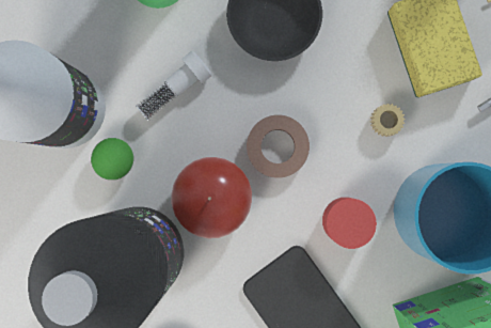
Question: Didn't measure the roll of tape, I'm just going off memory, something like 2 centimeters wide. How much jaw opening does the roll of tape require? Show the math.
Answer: Distance ~ 81.6 cm
Opposite edges: (247, 146), (309, 146)
Size in pixels = 309 - 247 = 62 px
Focal length ~ 870 px
Physical size = distance * size in pixels / focal length = 81.6 * 62 / 870 = 5.8 cm
